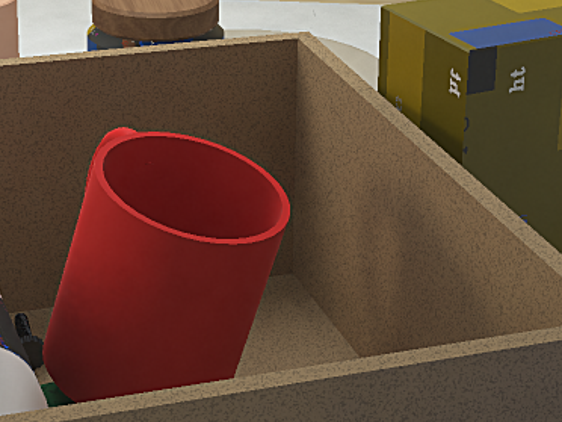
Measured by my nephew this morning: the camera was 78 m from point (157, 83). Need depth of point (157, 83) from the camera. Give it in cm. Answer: That 78 m doesn't fit this picture. I'd estimate 77.6 cm.
